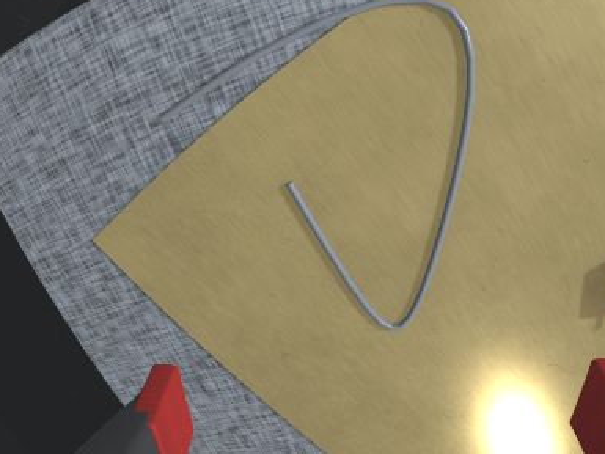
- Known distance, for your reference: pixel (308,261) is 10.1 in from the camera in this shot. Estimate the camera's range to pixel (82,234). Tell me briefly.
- The depth is 10.4 in.
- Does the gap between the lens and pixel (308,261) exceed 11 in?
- No
